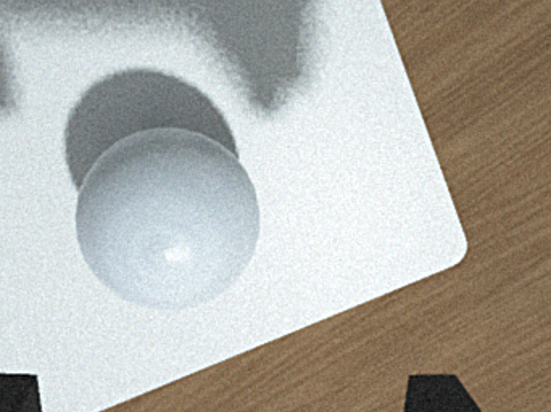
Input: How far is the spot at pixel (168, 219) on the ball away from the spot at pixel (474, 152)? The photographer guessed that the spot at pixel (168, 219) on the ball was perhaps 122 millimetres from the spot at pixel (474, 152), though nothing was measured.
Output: approximately 137 millimetres
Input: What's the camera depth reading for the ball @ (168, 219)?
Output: approximately 195 millimetres
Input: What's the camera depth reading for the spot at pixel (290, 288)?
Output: approximately 279 millimetres
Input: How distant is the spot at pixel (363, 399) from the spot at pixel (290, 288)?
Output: approximately 71 millimetres
